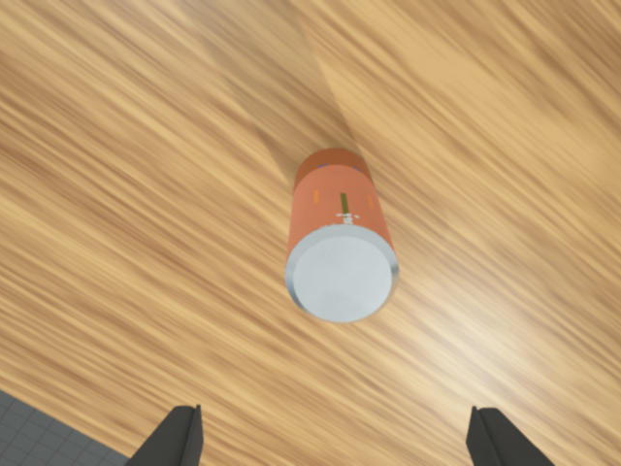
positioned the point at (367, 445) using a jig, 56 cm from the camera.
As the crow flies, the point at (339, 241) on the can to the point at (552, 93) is 24 cm.
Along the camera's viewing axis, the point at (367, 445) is 56 cm out.
